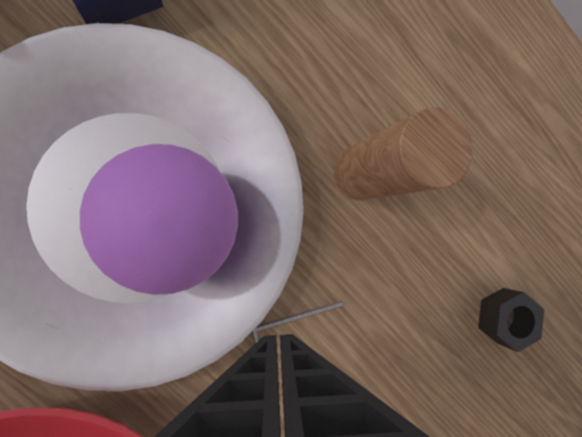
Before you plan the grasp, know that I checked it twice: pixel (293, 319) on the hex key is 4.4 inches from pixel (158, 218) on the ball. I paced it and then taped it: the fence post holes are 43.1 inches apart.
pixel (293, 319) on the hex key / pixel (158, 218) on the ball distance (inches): 4.4
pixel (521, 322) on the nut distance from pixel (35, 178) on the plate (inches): 11.7
